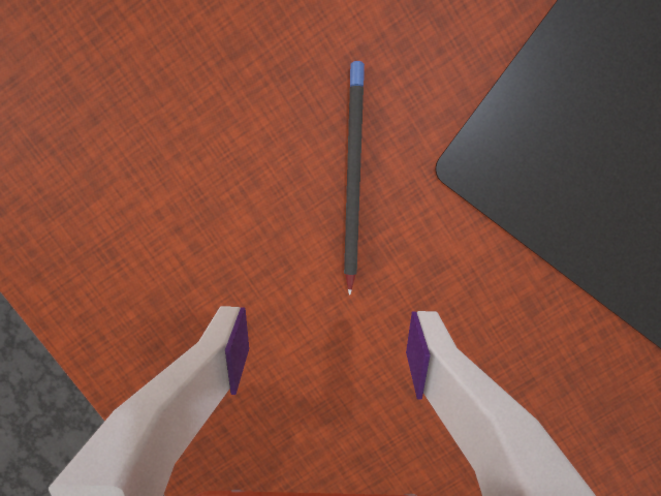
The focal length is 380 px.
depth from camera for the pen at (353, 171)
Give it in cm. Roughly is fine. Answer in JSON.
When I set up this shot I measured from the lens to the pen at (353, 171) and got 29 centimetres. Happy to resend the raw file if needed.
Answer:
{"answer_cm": 29}
